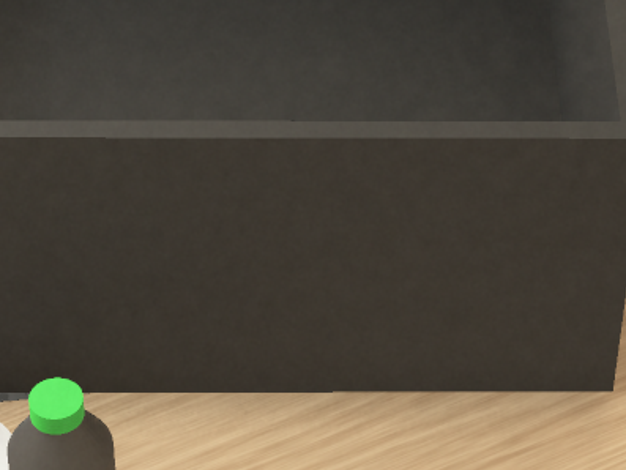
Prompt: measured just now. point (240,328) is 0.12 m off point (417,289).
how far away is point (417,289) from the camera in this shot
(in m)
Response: About 1.67 m.

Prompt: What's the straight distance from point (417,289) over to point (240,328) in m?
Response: 0.12 m.

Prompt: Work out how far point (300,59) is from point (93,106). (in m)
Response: About 0.16 m.

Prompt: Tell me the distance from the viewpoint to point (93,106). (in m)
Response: About 1.93 m.

